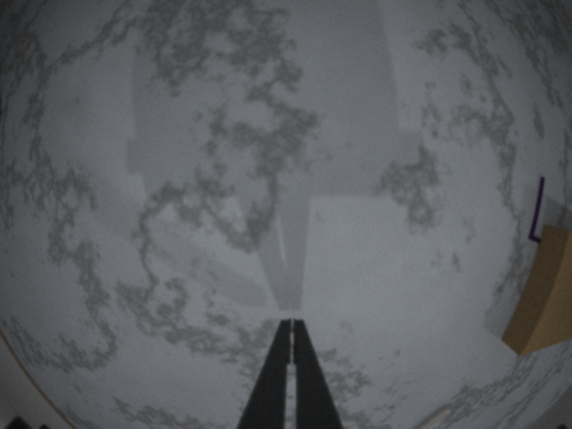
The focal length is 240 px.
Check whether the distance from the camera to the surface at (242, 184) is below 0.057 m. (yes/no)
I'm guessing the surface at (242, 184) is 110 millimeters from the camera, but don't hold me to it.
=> no
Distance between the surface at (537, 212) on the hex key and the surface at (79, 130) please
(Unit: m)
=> About 0.257 m apart.
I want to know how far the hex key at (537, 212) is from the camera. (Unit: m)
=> Maybe 0.087 m.
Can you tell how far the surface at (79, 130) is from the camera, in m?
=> Roughly 0.089 m from the viewpoint.
